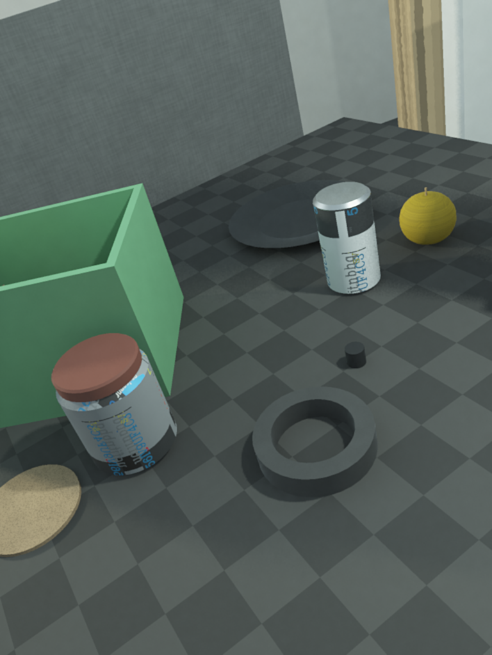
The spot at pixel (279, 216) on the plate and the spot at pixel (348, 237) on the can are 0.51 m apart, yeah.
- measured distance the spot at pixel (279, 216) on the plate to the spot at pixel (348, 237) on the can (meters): 0.51
